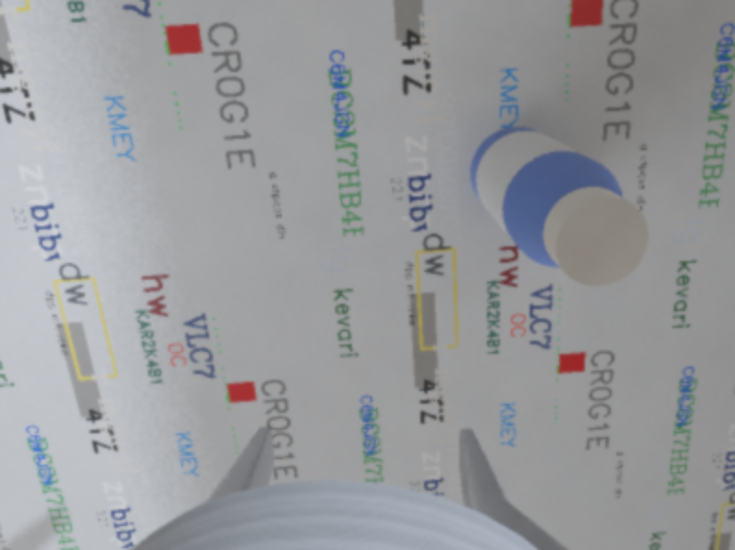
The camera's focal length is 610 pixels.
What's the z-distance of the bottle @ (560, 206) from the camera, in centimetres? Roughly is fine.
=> 20 centimetres
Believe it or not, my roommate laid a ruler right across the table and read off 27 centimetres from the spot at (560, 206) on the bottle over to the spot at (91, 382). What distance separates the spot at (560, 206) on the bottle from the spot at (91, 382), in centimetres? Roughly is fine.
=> 27 centimetres
